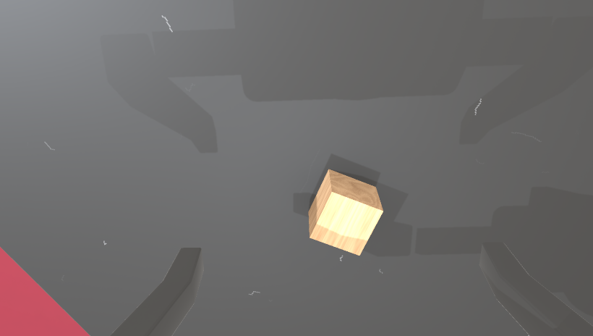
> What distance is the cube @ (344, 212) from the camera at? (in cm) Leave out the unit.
23.5
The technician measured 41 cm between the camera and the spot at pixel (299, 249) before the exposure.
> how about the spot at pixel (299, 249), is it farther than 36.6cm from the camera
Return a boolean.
True
